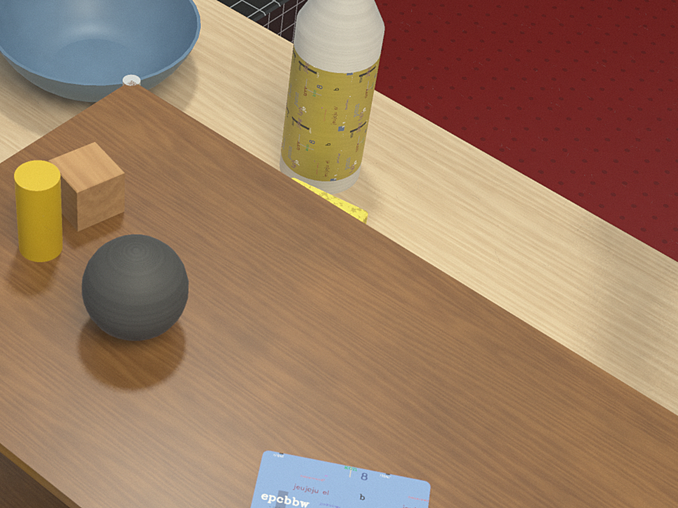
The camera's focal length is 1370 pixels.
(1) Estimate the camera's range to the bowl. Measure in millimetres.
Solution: 1235
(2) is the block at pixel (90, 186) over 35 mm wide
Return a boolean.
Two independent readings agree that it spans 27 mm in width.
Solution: False.
